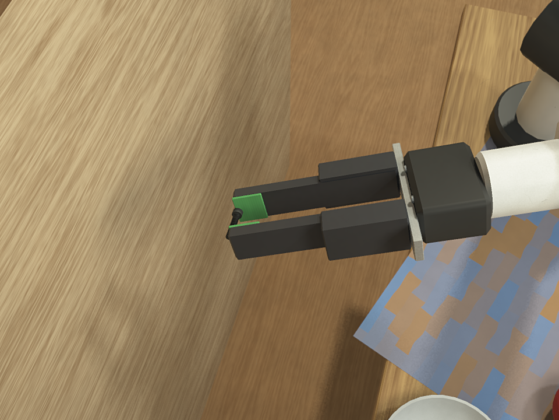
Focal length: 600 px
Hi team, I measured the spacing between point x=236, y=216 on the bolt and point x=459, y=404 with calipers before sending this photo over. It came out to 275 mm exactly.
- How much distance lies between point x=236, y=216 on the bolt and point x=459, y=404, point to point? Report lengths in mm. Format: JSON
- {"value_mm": 275}
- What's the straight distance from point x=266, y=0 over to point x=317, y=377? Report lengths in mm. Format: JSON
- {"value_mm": 617}
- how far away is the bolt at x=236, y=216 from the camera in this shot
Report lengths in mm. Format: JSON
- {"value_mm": 346}
